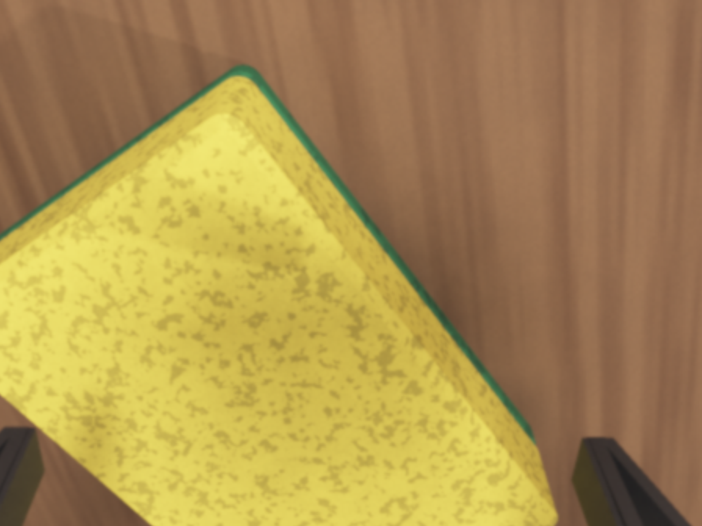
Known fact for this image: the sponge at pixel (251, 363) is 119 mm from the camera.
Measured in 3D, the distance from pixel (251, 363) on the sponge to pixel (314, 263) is 20 mm.
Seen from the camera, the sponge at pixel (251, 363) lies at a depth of 119 mm.
